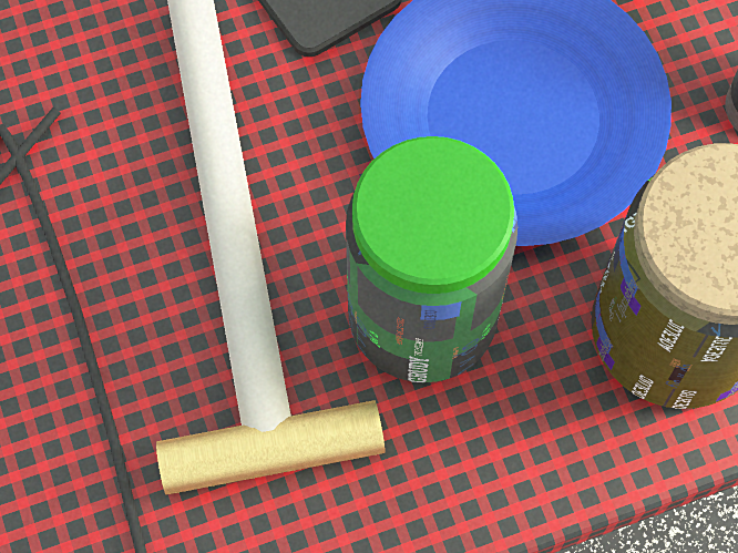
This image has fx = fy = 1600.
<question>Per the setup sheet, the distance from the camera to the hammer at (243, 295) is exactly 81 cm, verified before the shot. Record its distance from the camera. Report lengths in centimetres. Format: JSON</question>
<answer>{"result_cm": 81}</answer>
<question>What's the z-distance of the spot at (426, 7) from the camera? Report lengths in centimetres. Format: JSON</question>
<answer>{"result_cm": 87.9}</answer>
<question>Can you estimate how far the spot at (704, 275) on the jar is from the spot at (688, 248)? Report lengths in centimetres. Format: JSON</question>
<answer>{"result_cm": 1.4}</answer>
